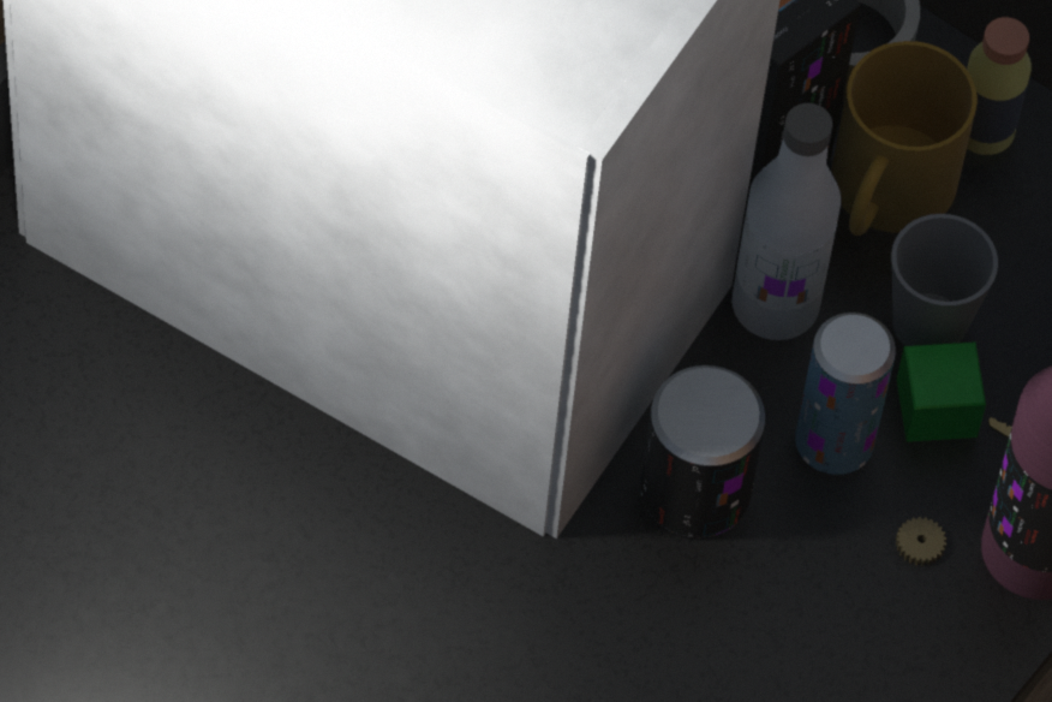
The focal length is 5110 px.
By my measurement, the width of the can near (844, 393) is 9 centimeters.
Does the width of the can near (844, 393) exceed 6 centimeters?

Yes

